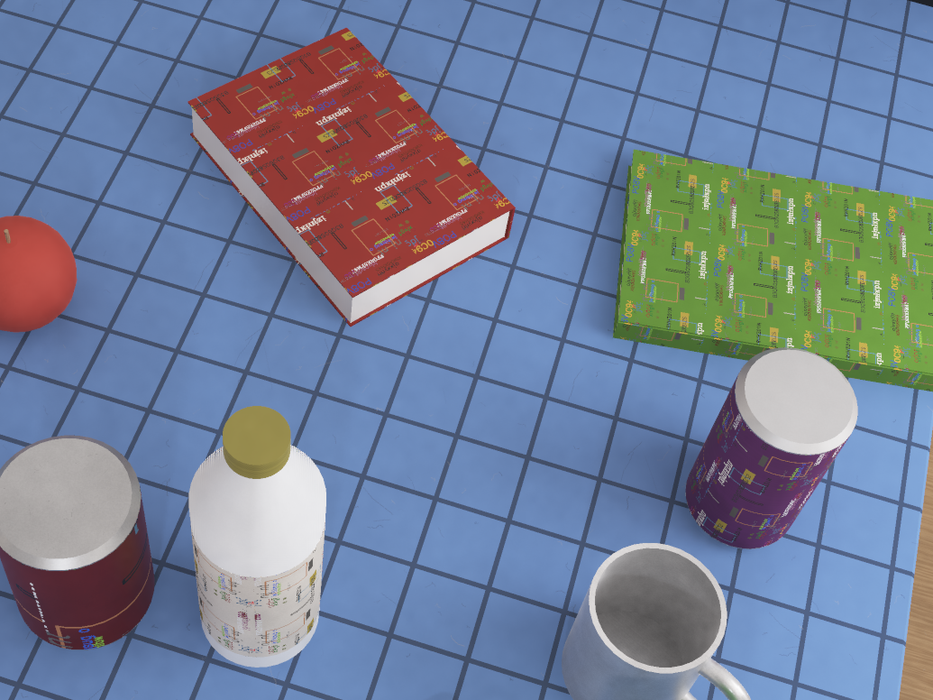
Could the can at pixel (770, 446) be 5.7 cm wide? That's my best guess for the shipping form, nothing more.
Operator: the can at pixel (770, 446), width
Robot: approximately 6.4 cm
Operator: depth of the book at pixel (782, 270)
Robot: approximately 96.4 cm
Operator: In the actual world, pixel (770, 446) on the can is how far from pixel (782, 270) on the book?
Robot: approximately 22 cm
